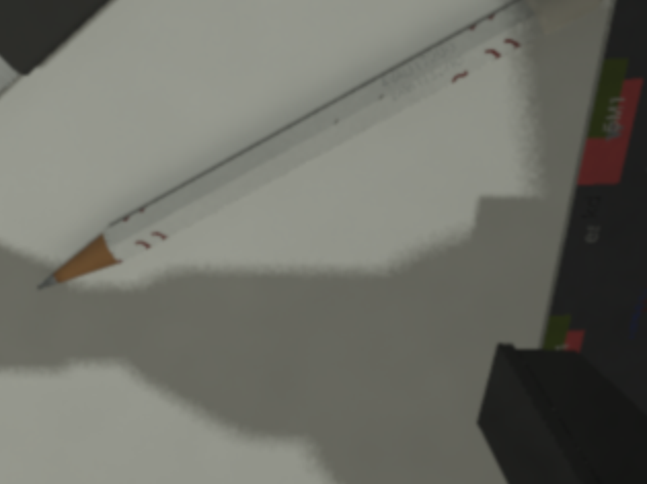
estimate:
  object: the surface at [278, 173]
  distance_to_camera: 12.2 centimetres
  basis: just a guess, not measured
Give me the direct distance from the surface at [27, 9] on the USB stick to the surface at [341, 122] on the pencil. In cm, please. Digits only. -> 5.4
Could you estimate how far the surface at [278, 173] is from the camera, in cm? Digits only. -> 15.9
